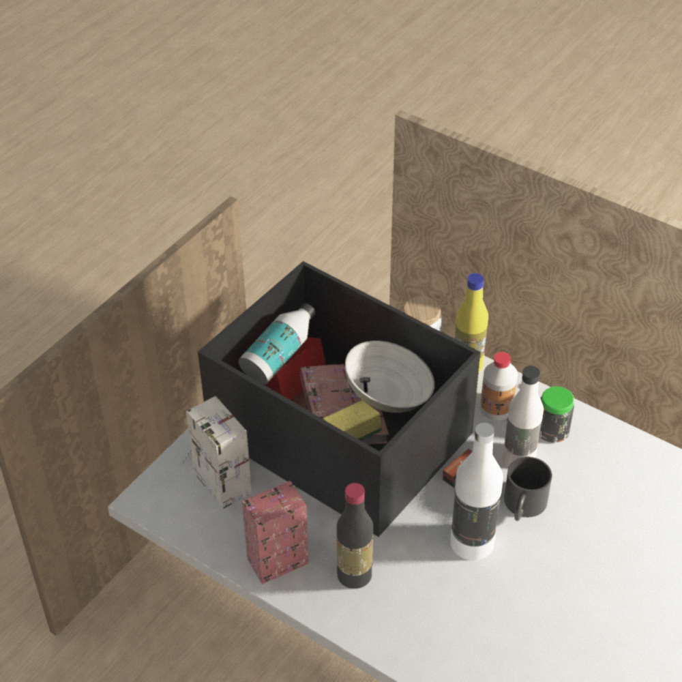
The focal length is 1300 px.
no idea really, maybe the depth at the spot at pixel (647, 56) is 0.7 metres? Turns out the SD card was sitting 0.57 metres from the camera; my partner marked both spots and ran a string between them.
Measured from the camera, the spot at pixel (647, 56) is 4.5 metres away.
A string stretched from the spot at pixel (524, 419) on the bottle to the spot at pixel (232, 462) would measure 0.5 metres.
